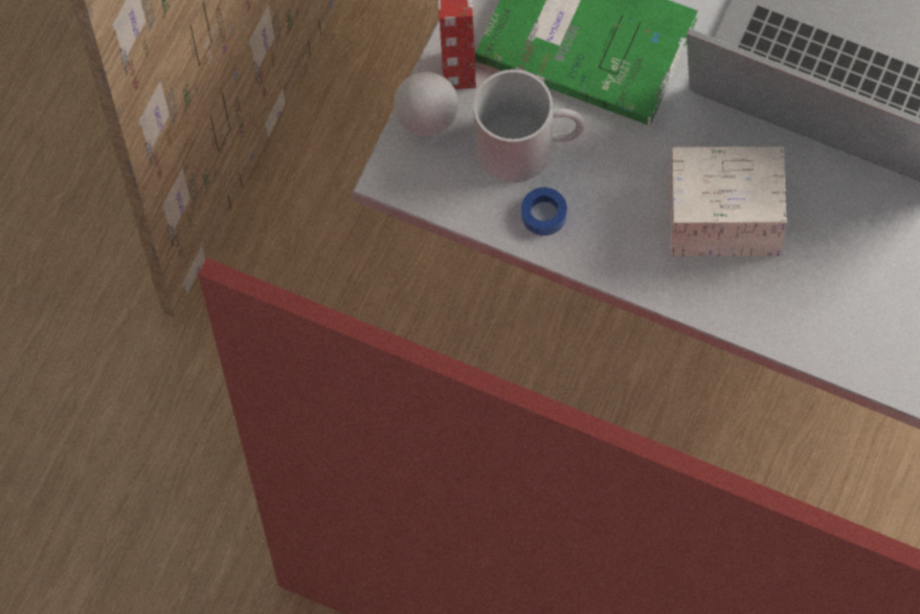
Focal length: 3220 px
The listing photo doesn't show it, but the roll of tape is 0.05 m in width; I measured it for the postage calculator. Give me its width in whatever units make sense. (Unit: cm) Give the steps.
Physical size = 5.0 cm (given)
So the width is 5.0 cm.
